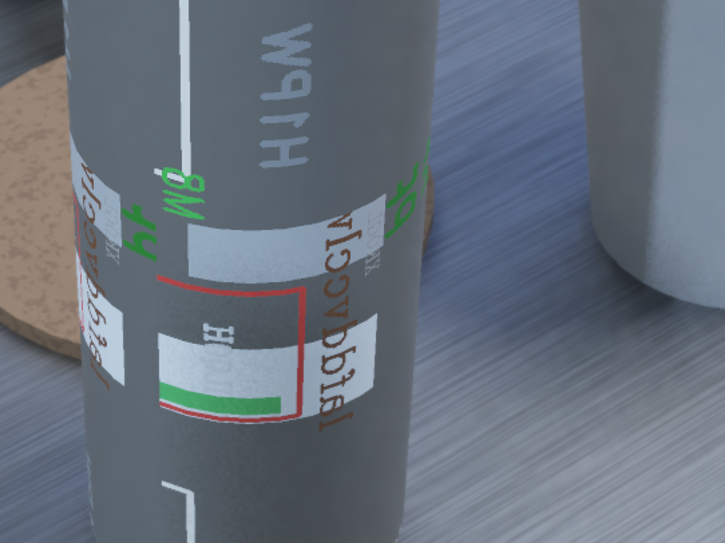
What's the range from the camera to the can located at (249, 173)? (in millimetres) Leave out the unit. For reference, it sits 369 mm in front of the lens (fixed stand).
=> 369
